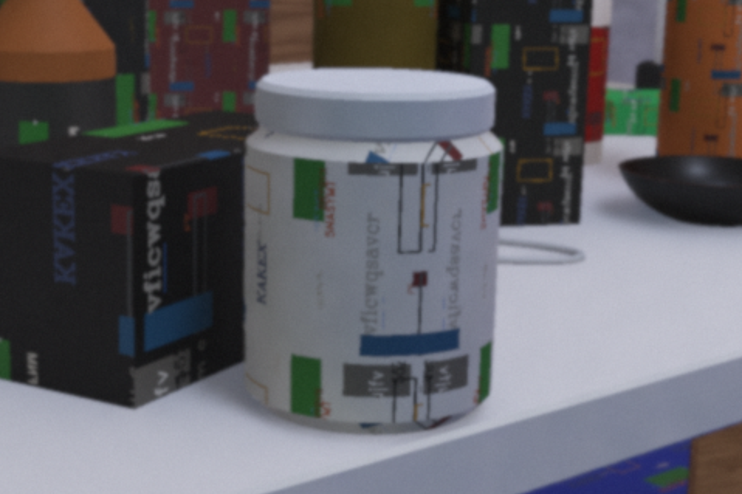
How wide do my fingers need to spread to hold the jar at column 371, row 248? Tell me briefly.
I'd estimate 80 mm.
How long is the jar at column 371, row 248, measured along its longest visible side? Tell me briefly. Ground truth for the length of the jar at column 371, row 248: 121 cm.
About 121 mm, going by the photo. Is 121 cm a typo?
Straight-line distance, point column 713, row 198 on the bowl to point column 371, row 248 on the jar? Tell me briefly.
Close to 370 mm.
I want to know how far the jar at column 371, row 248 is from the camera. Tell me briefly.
Approximately 446 mm.
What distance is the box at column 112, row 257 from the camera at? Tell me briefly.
477 mm.
